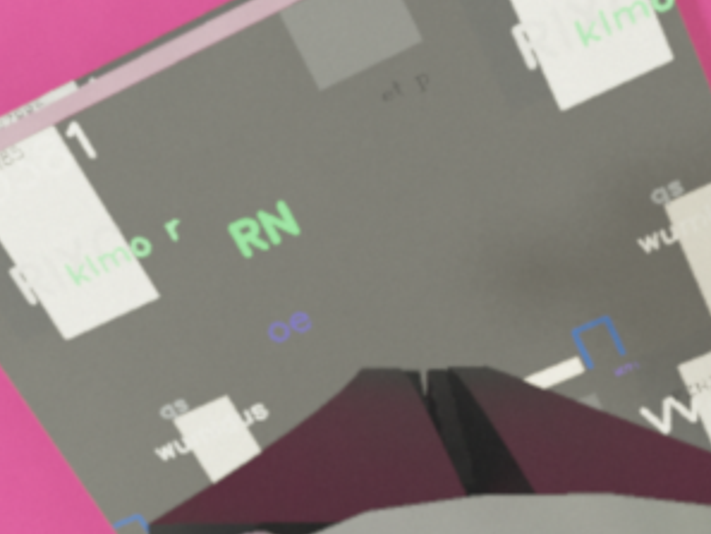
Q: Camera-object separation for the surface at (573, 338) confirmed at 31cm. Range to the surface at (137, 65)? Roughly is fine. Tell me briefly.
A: That's 30cm.
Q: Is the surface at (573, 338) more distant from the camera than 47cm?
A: No.
